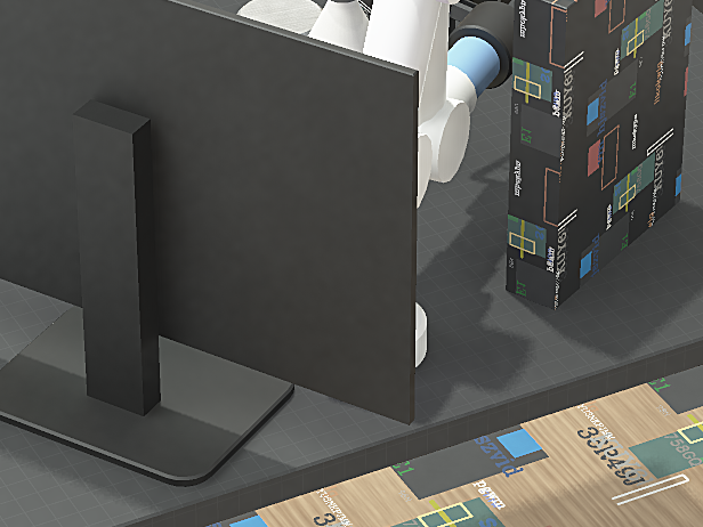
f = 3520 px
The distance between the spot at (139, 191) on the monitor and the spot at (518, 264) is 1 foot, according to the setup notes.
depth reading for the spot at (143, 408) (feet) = 7.1
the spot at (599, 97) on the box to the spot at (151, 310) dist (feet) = 1
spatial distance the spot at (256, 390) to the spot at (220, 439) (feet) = 0.2
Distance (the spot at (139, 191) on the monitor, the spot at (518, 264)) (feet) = 1
